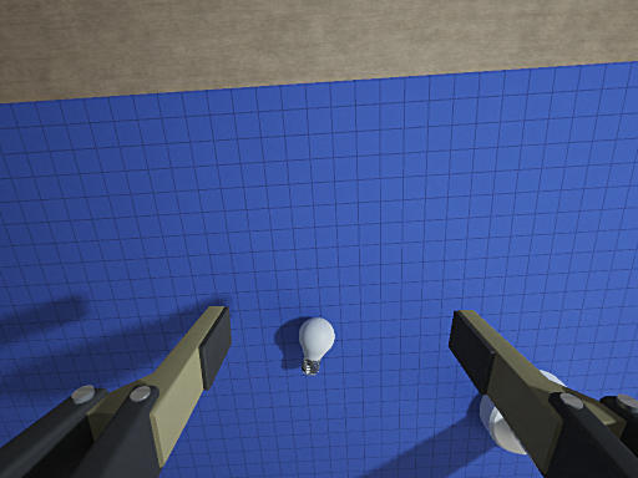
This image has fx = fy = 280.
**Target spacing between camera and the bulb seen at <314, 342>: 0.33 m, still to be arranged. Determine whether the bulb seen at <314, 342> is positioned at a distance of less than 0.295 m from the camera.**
yes

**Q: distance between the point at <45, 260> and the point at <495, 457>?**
roughly 0.501 m

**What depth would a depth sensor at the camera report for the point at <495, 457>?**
roughly 0.316 m

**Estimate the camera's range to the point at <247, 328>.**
roughly 0.272 m

